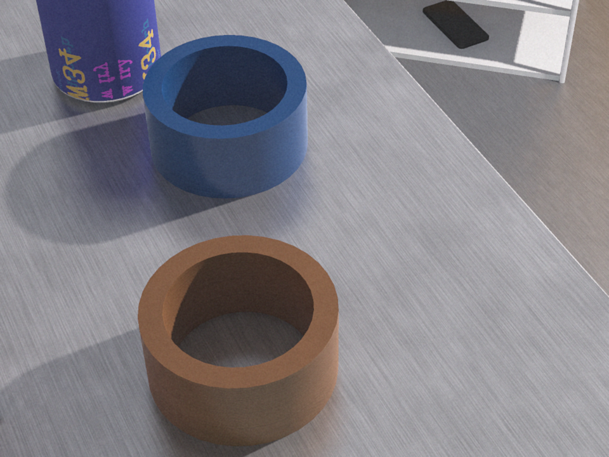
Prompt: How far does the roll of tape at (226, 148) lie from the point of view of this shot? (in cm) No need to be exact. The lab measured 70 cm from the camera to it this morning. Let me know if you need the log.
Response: 70

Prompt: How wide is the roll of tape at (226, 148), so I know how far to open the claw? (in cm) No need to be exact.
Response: 10

